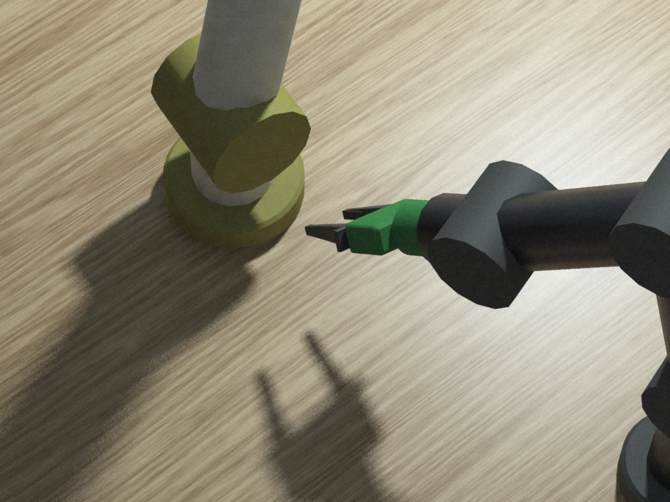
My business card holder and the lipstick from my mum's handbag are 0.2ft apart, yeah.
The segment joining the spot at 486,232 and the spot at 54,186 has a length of 1.9ft.
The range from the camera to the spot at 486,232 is 5.8ft.
